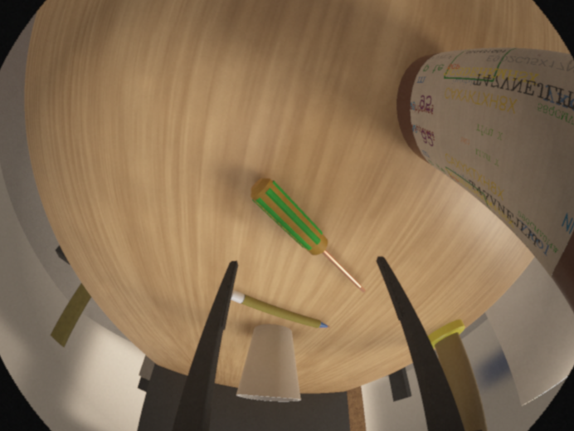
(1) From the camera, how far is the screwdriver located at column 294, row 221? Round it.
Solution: ~0.11 meters
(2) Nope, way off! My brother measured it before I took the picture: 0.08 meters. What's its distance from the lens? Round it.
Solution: 0.08 meters
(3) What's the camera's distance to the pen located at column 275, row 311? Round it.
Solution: ~0.13 meters
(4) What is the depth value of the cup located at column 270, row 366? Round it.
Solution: ~0.12 meters
